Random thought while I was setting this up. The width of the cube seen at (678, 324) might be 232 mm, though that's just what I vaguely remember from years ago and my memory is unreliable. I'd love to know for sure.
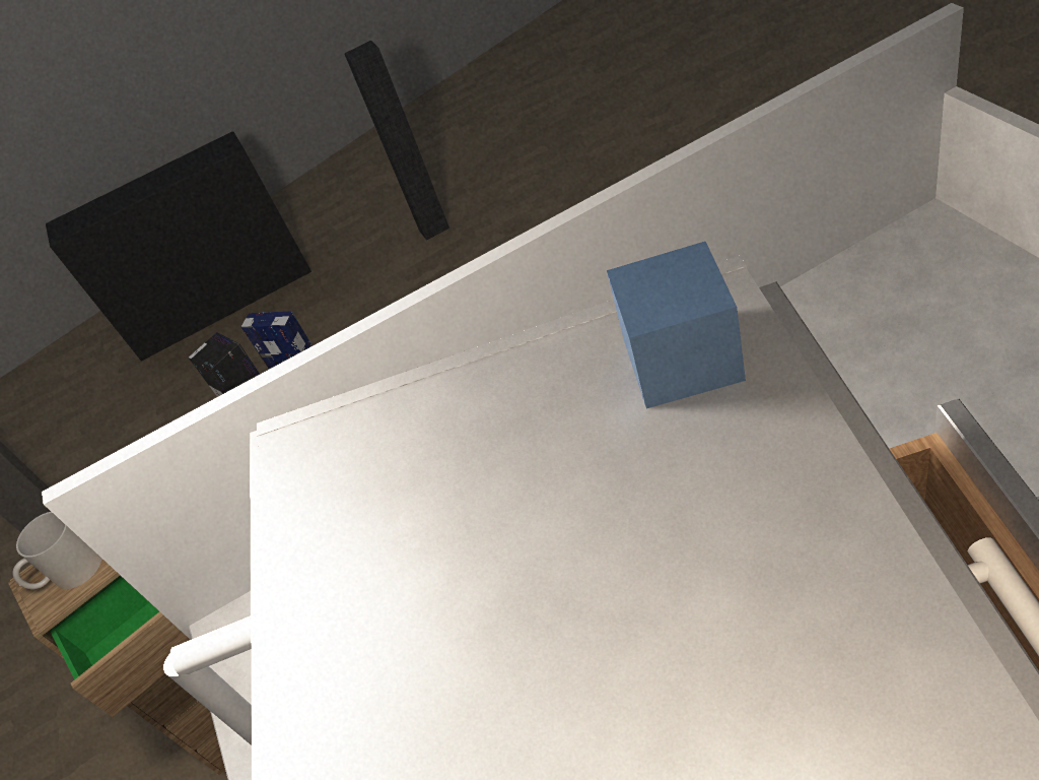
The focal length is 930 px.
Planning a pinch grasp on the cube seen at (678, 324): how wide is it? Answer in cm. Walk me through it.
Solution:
Distance from the camera ≈ 33.7 cm
Opposite edges: (624, 339), (736, 307)
Apparent span = √((736 - 624)² + (339 - 307)²) = 116 px
Actual span = distance from the camera × apparent span / focal length = 33.7 × 116 / 930 = 4.2 cm
